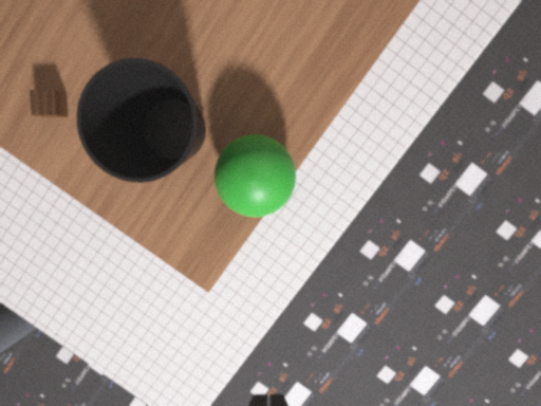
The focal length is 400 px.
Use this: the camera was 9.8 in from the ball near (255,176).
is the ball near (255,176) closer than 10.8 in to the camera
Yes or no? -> Yes
